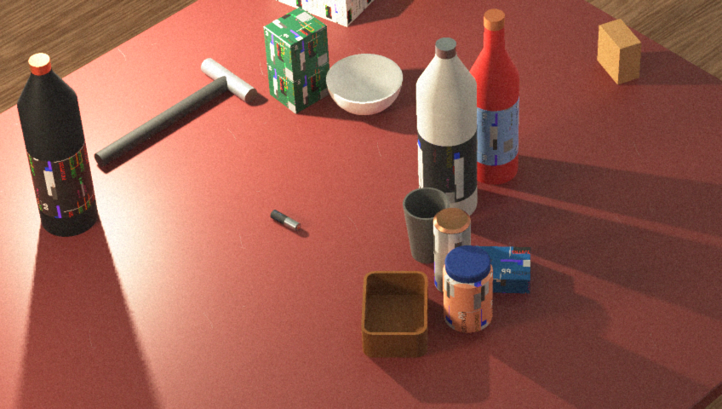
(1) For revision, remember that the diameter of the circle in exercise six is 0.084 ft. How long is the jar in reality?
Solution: 0.4 ft.
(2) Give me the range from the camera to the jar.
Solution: 9.3 ft.
